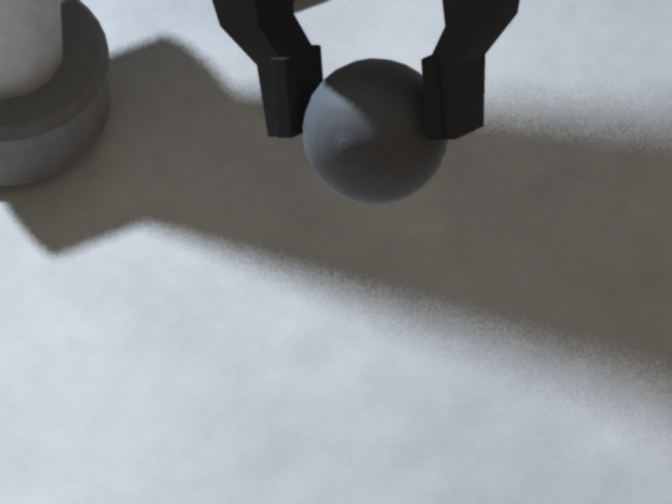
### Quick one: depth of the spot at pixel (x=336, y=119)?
44.3 in.

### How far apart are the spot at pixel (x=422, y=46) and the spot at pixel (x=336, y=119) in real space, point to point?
17.7 in.

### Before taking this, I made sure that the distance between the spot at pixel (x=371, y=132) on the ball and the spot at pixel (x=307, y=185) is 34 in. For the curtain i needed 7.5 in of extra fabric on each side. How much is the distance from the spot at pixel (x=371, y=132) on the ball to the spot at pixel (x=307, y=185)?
34 in.

